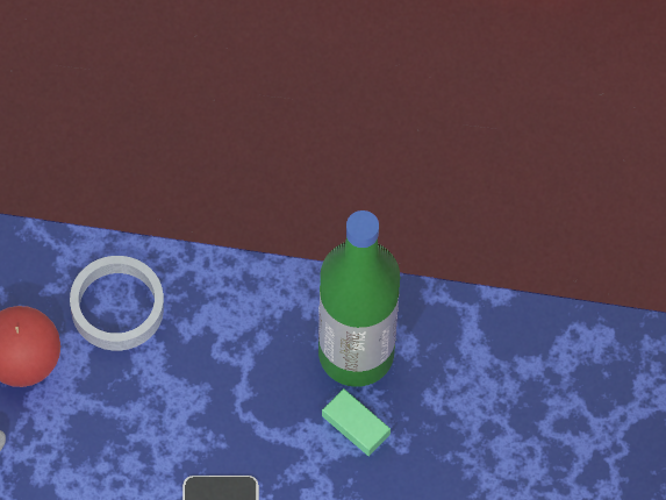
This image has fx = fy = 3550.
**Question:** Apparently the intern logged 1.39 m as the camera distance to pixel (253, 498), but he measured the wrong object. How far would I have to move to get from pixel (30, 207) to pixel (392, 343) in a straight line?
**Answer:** 1.07 m

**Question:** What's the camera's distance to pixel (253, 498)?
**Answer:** 3.46 m

